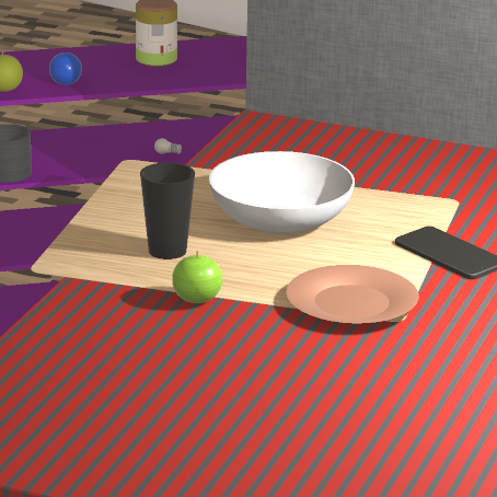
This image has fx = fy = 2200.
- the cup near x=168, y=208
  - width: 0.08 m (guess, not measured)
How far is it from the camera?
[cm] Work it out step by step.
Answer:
True size ≈ 5.9 cm
Edges: (145, 210), (191, 210)
Size in the image = 191 − 145 = 46 px
Distance from the camera = focal length × true size / size in the image = 2200 × 5.9 / 46 = 282.2 cm
